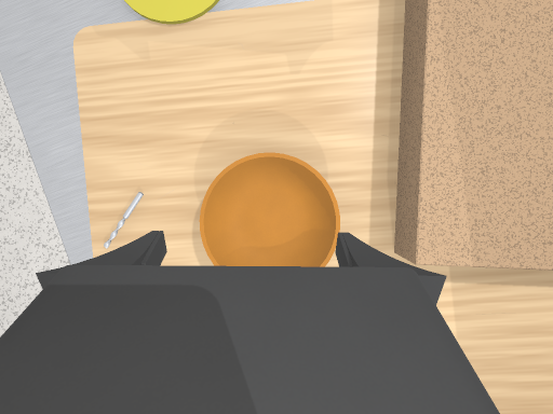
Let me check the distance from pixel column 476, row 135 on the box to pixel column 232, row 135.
Somewhere around 167 mm.
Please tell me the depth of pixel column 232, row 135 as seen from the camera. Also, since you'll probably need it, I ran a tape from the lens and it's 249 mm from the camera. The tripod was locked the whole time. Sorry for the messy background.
That's given as 249 mm.
